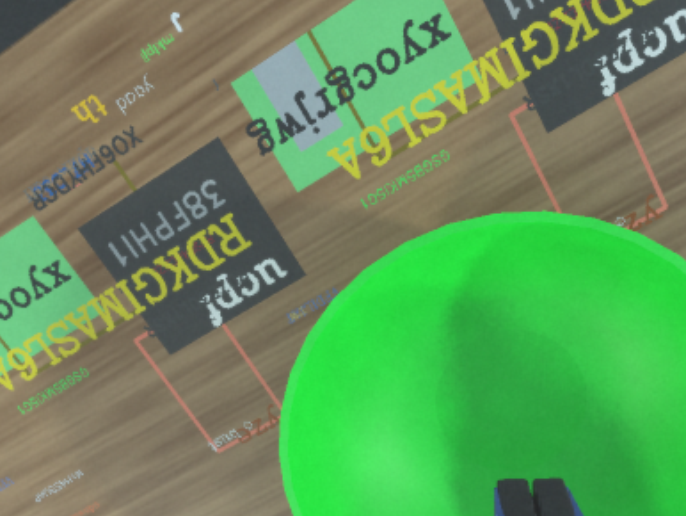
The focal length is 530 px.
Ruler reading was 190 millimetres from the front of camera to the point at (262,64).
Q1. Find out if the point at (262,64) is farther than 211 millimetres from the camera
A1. No.

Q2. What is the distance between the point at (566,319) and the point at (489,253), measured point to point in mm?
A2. 40 millimetres.

